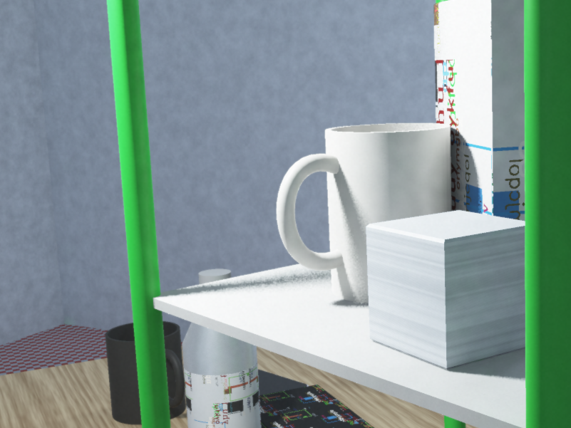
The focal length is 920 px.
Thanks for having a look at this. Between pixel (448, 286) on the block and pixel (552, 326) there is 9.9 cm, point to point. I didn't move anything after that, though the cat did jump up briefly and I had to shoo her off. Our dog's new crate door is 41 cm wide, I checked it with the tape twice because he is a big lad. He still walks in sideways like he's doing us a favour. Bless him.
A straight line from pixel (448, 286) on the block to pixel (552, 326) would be 9.9 cm long.
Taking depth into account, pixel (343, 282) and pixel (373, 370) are 14.3 cm apart.
